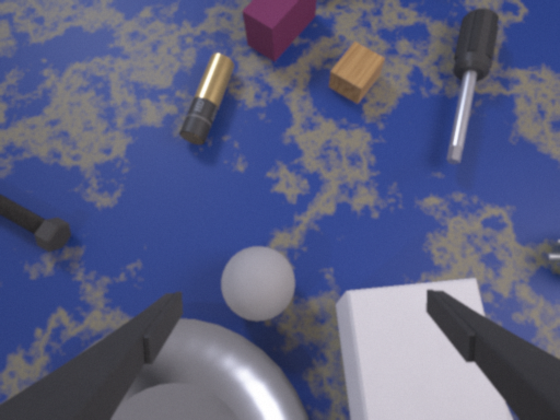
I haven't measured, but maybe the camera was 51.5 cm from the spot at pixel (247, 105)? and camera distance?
Depth: 31.8 cm.
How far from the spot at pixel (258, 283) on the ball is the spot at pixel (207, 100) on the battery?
Approximately 13.8 cm.
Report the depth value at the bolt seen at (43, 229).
The bolt seen at (43, 229) sits about 27.3 cm away.
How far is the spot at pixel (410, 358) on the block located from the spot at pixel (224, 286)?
Around 10.4 cm, point to point.
